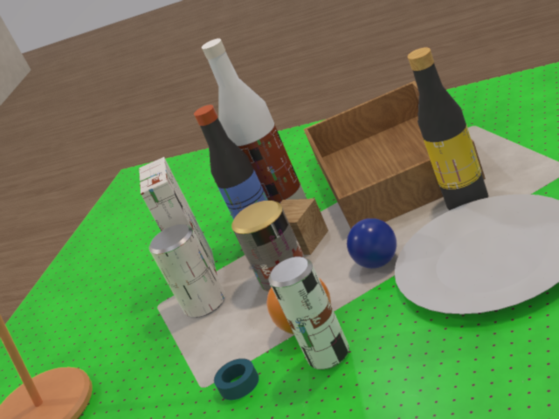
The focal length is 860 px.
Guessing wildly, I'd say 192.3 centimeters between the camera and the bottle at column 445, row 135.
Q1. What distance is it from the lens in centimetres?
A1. Approximately 111.9 centimeters.

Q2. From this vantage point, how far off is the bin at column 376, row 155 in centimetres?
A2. I'd estimate 141.3 centimeters.

